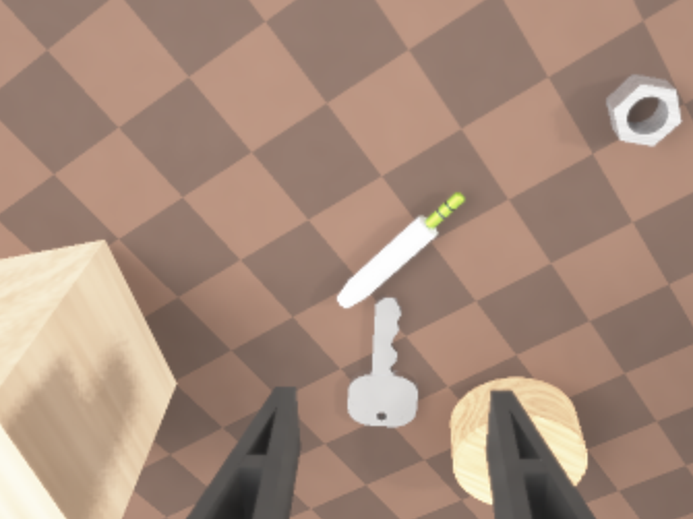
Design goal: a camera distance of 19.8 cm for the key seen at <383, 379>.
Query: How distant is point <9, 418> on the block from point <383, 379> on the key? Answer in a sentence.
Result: Taking depth into account, point <383, 379> on the key and point <9, 418> on the block are 11.8 cm apart.
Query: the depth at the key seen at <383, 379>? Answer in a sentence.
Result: The depth at the key seen at <383, 379> is 24.3 cm.
